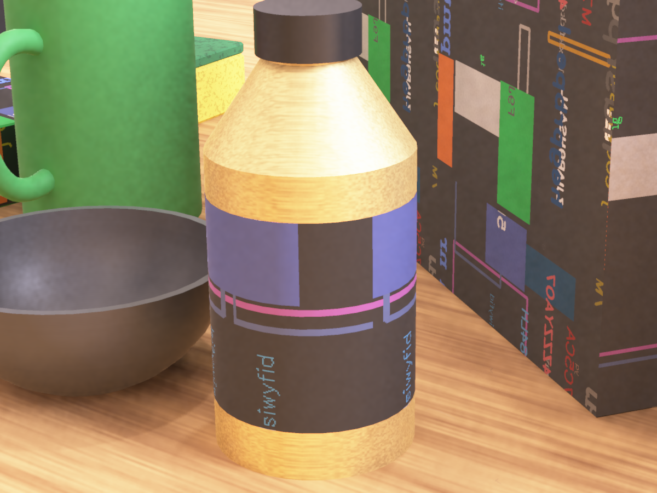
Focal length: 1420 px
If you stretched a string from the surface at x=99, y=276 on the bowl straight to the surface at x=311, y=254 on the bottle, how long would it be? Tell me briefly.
Roughly 0.151 metres.
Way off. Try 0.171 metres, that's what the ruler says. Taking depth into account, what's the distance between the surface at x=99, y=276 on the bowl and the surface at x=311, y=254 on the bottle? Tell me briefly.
Straight line: 0.171 metres.
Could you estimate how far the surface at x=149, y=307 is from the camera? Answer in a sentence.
That's 0.485 metres.
